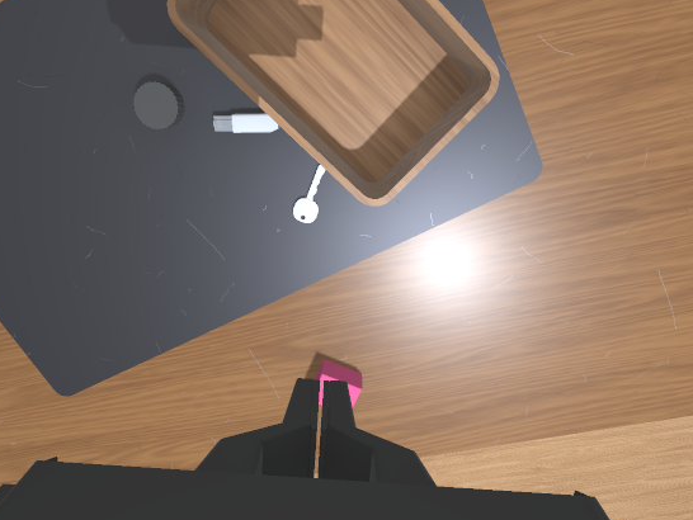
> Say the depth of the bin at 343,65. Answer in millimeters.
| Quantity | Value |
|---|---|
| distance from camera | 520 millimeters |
520 millimeters
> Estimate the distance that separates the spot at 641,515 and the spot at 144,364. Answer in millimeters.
2225 millimeters
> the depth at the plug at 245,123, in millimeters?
528 millimeters
